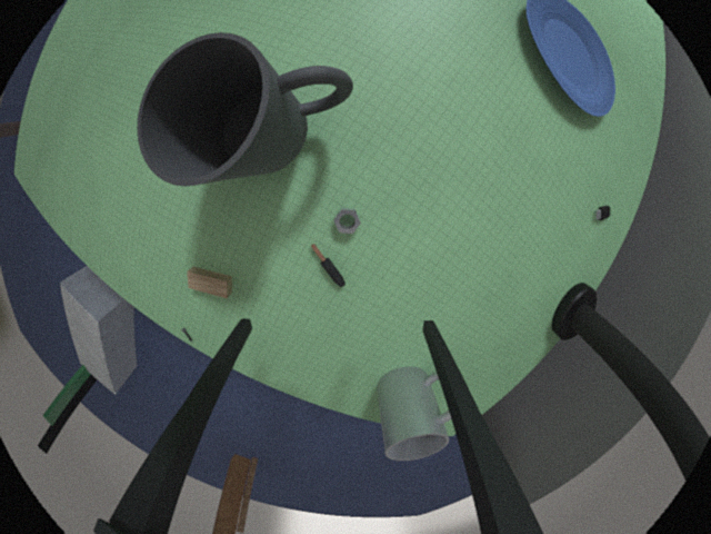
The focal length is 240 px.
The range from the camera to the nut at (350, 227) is 0.202 metres.
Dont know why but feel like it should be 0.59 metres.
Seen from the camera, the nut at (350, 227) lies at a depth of 0.202 metres.
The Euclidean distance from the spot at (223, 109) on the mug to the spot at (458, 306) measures 0.289 metres.
